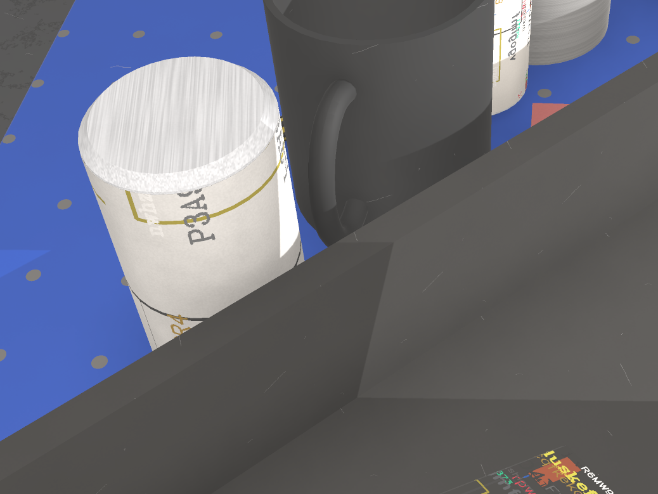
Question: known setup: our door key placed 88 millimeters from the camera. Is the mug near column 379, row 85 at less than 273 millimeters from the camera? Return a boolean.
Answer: false

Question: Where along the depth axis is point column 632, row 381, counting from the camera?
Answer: roughly 392 millimeters

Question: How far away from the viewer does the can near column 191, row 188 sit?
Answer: roughly 319 millimeters

